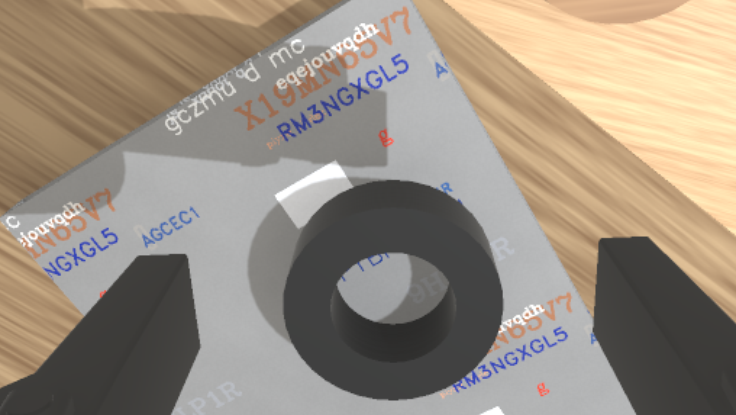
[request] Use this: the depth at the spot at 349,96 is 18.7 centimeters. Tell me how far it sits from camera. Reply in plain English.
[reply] No need to estimate: it's 18.7 centimeters.
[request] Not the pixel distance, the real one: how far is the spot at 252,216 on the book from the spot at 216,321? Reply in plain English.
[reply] It comes to 3.5 centimeters.
